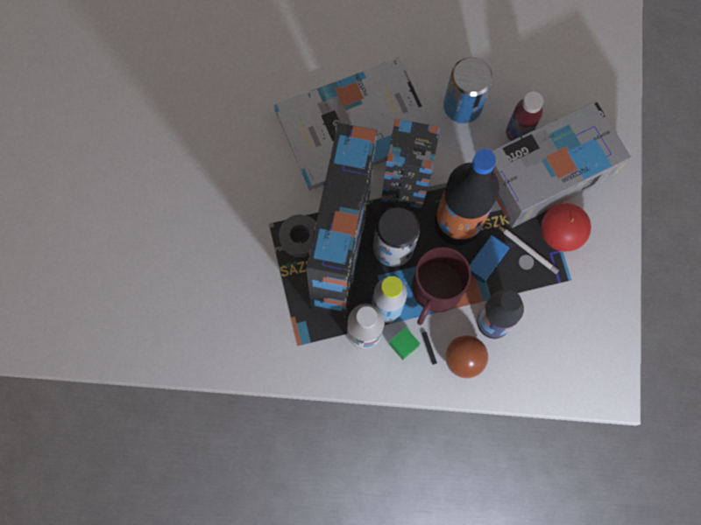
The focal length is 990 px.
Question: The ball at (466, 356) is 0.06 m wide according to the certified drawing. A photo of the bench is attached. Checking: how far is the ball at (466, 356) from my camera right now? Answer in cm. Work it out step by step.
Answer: Actual span ≈ 6.0 cm (given)
Endpoints: (451, 341), (481, 372)
Span in the image = √((481 − 451)² + (372 − 341)²) = 43 px
Depth = focal length × actual span ÷ span in the image = 990 × 6.0 ÷ 43 = 138.1 cm
